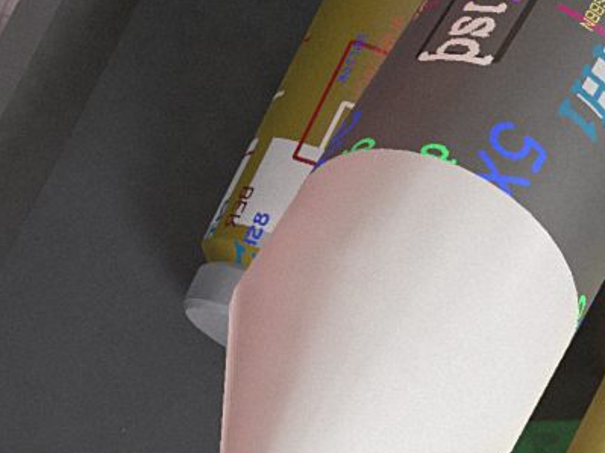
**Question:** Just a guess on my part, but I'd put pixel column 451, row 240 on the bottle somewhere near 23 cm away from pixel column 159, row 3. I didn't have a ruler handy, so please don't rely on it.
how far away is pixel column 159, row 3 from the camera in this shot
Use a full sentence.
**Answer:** The depth of pixel column 159, row 3 is 86.2 cm.

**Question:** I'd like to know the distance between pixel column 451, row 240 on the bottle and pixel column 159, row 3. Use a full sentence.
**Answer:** In the real scene, pixel column 451, row 240 on the bottle and pixel column 159, row 3 are separated by 23.9 cm, point to point.

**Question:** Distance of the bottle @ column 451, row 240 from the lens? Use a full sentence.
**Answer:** Seen from the camera, the bottle @ column 451, row 240 lies at a depth of 64.8 cm.

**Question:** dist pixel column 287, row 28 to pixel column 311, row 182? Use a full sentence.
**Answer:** The 3D distance between pixel column 287, row 28 and pixel column 311, row 182 comes to 19.1 cm.

